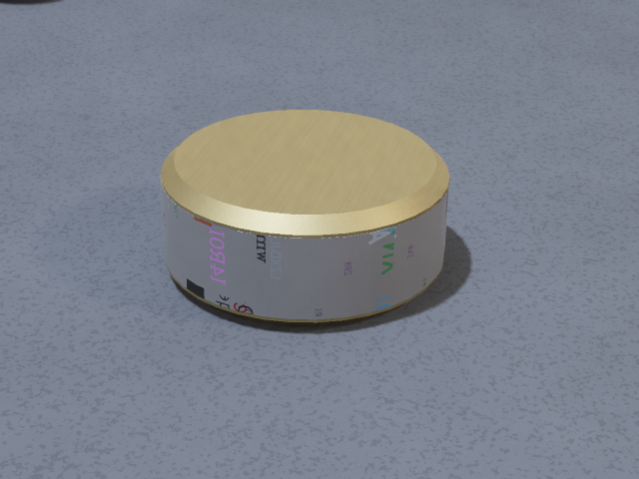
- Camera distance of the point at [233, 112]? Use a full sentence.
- The point at [233, 112] is at a depth of 475 millimetres.
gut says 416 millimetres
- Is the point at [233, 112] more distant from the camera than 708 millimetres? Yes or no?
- No.
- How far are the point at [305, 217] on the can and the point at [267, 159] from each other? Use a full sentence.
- Taking depth into account, the point at [305, 217] on the can and the point at [267, 159] are 39 millimetres apart.
